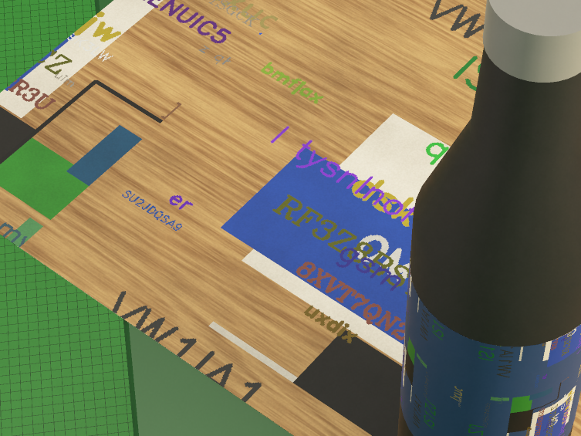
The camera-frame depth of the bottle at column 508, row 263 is 0.496 meters.
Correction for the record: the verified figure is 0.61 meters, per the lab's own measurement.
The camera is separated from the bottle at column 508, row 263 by 0.61 meters.
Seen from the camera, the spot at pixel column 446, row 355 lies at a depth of 0.659 meters.
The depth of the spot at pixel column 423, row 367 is 0.68 meters.
